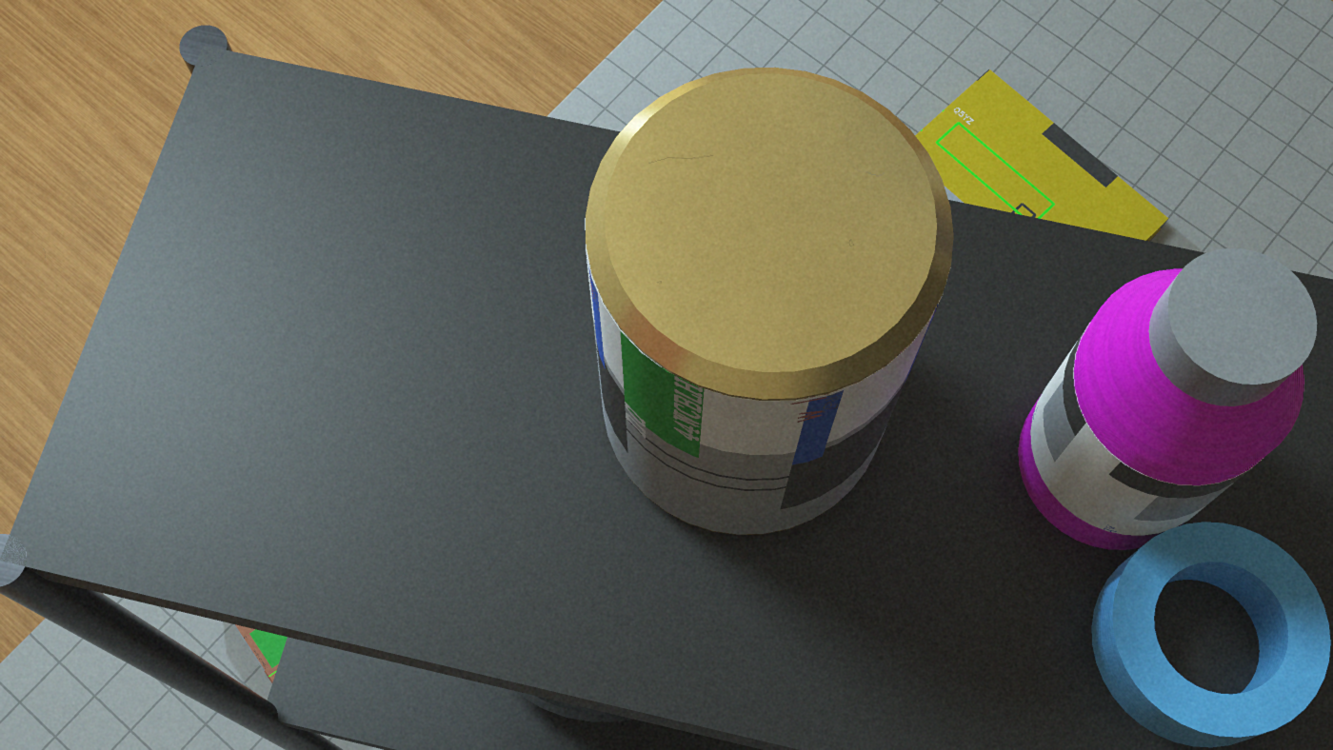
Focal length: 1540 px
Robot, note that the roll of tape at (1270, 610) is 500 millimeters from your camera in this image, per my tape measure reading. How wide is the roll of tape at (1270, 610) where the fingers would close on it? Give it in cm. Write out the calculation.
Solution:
Depth ≈ 50.0 cm (your figure)
Opposite edges: (1125, 710), (1298, 563)
Apparent span = √((1298 − 1125)² + (710 − 563)²) = 227 px
Actual span = depth × apparent span / focal length = 50.0 × 227 / 1540 = 7.4 cm
